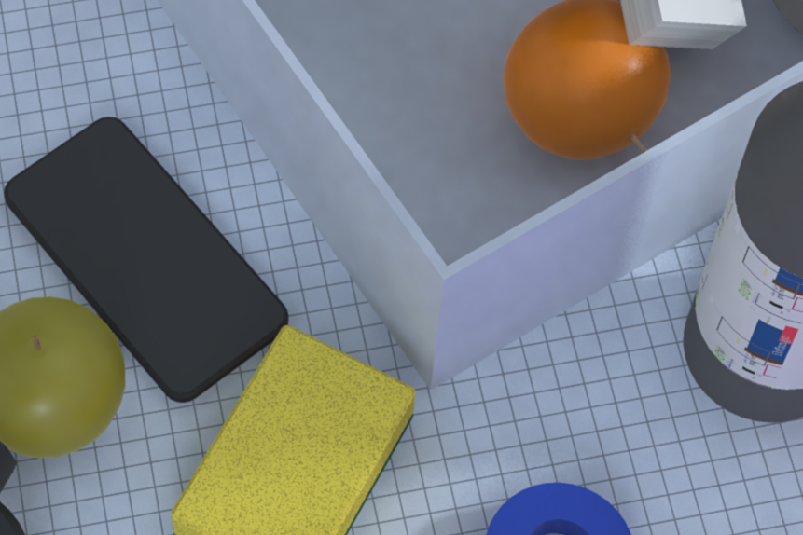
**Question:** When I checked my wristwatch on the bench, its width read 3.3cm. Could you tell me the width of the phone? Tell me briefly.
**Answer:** The phone has a width of 6.9cm.

